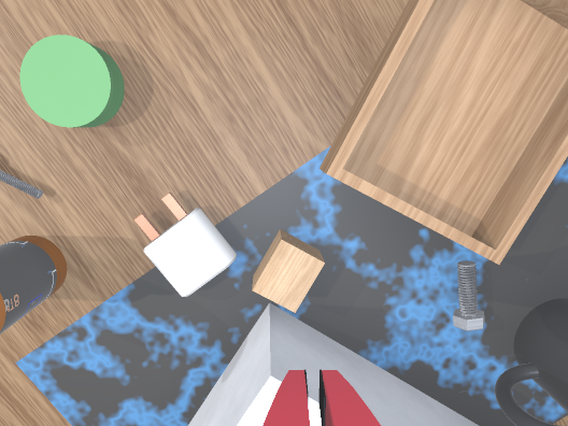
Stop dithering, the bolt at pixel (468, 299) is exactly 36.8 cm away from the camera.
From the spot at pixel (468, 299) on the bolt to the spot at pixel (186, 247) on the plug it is 22.9 cm.
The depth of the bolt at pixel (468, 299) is 36.8 cm.
